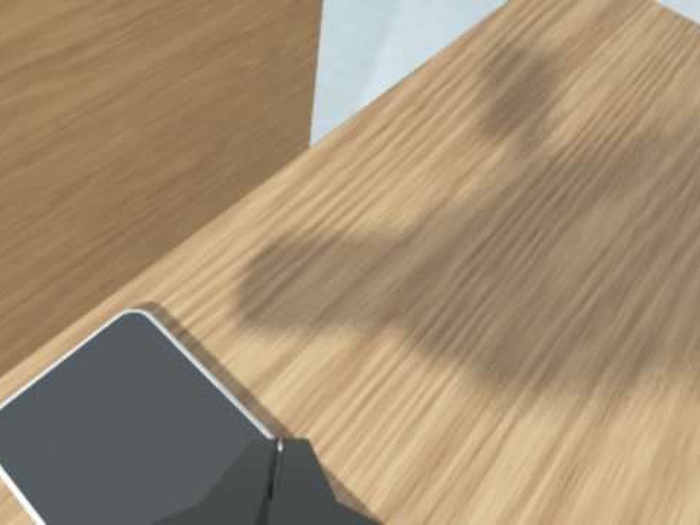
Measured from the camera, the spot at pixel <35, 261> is 54.4 centimeters away.
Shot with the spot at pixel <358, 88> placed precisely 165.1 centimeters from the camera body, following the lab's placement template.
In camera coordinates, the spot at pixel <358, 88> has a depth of 165.1 centimeters.
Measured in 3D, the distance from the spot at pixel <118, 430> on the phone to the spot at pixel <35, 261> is 47.6 centimeters.
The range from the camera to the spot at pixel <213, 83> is 59.1 centimeters.
